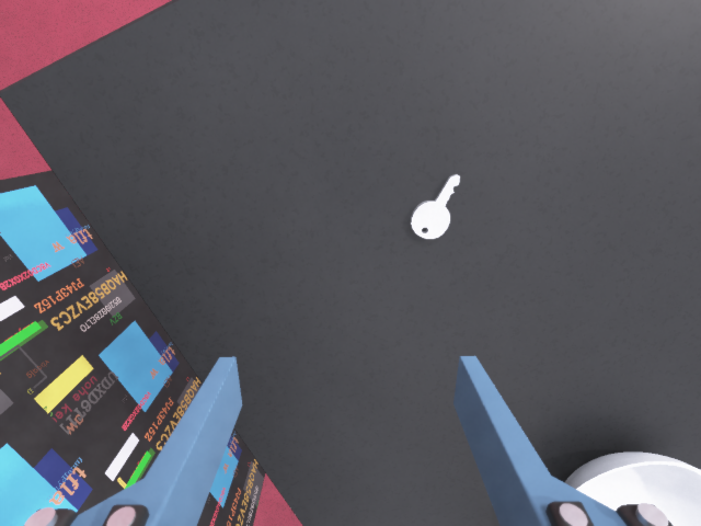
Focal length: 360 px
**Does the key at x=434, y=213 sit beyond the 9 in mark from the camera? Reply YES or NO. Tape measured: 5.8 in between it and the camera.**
NO

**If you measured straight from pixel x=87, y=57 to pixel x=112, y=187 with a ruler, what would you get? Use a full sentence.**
A straight line from pixel x=87, y=57 to pixel x=112, y=187 would be 1.8 in long.

